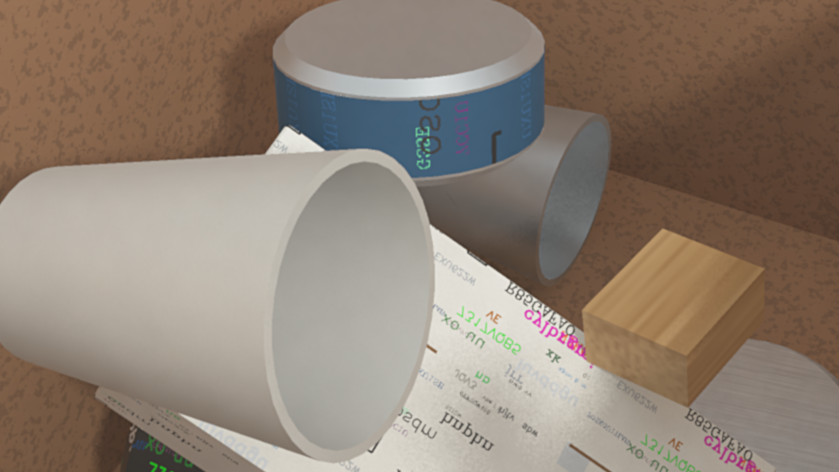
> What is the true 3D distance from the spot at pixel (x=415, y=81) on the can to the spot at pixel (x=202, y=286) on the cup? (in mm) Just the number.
125
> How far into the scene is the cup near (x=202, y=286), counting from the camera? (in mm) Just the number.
356
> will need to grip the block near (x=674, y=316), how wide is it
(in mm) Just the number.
44
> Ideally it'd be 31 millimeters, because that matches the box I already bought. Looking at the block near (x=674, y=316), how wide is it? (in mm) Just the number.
44
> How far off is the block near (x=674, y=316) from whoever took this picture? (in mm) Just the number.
457
